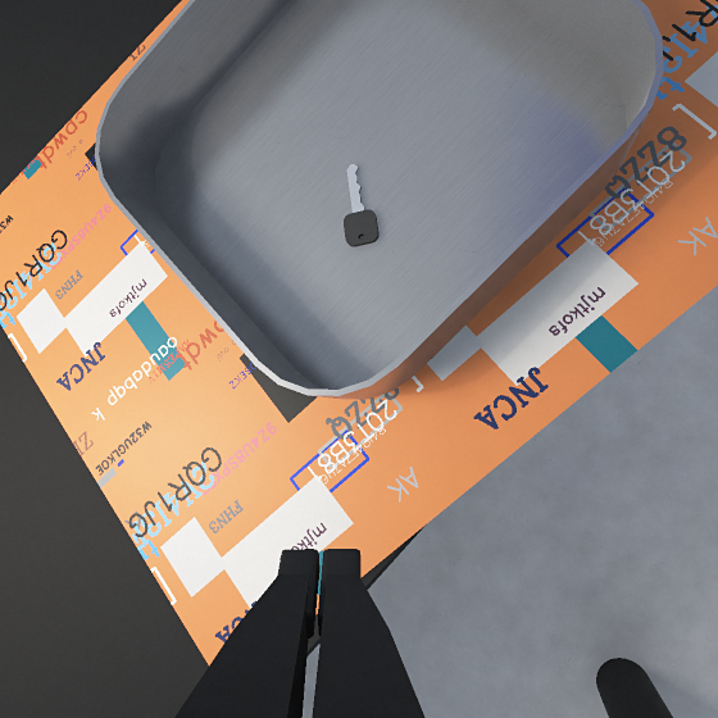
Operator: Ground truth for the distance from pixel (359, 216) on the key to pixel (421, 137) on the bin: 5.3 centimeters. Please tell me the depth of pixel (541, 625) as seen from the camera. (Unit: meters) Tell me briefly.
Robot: The camera is 0.811 meters from pixel (541, 625).
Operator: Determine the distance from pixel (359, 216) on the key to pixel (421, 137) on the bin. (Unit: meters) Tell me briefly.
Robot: It comes to 0.053 meters.
